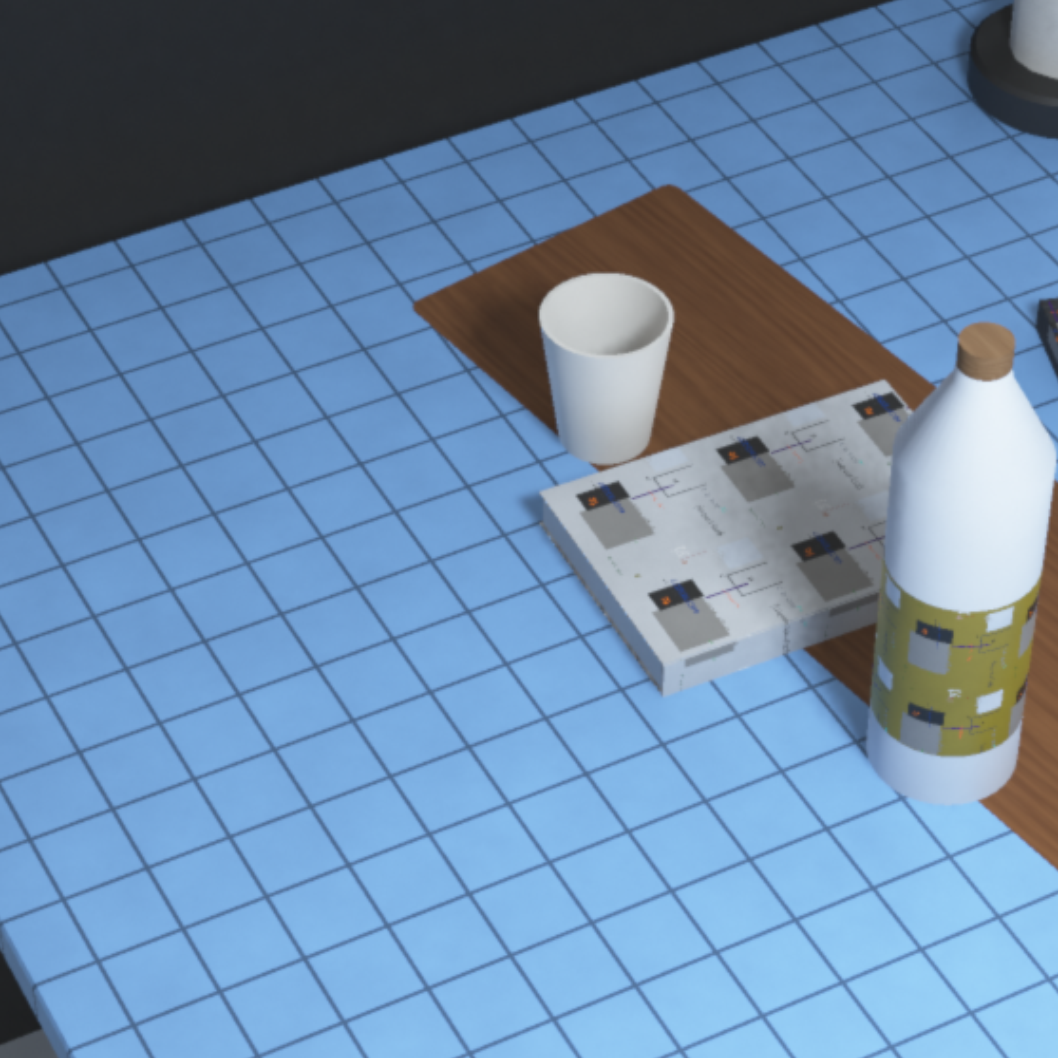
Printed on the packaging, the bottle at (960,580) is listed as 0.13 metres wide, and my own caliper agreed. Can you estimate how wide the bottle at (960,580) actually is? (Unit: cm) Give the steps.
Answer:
Actual size = 13.0 cm, as given
So the width is 13.0 cm.
